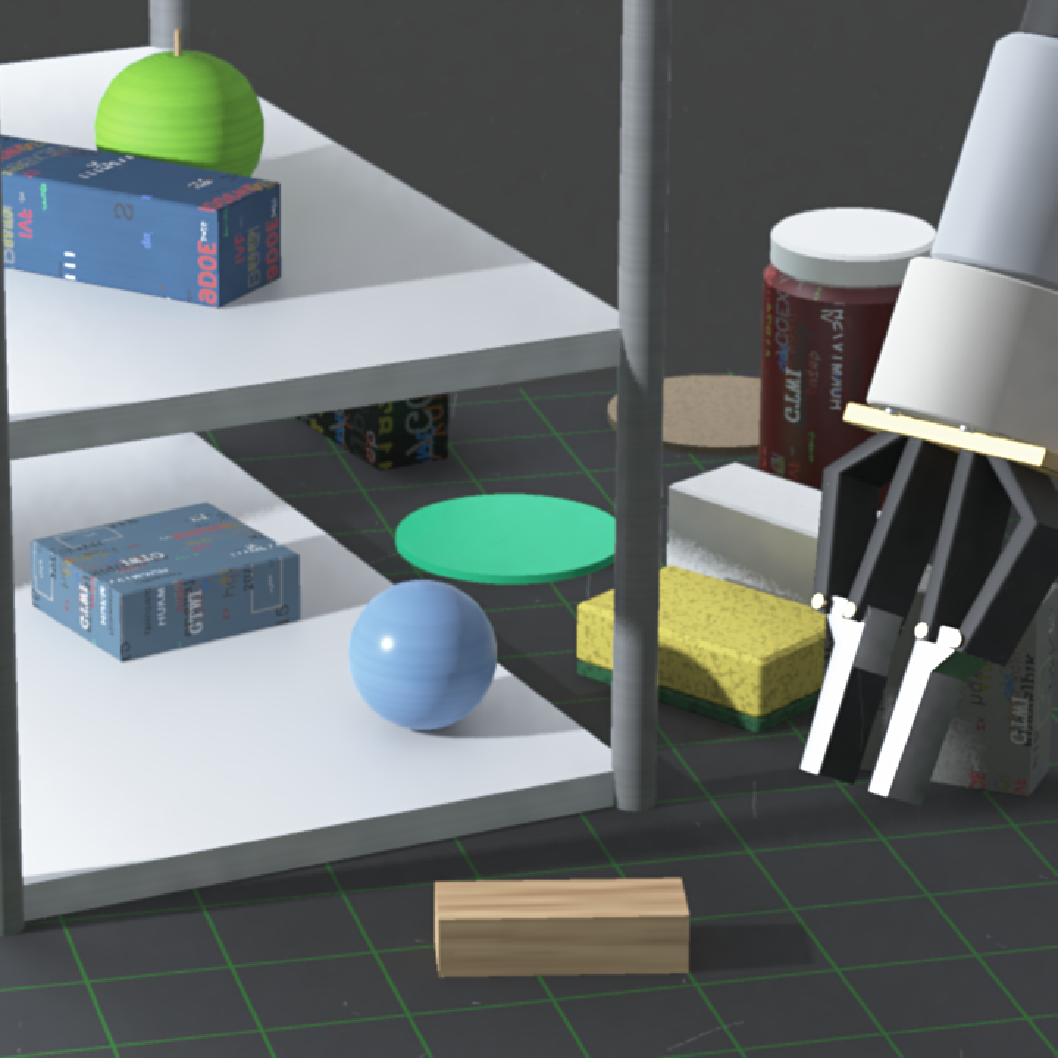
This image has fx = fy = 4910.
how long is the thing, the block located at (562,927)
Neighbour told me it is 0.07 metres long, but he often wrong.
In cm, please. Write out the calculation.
Distance from the camera ≈ 169.5 cm
Edges: (435, 929), (688, 925)
Span in the image = sqrt((688 - 435)^2 + (929 - 925)^2) = 253 px
Actual span = distance from the camera * span in the image / focal length = 169.5 * 253 / 4910 = 8.7 cm
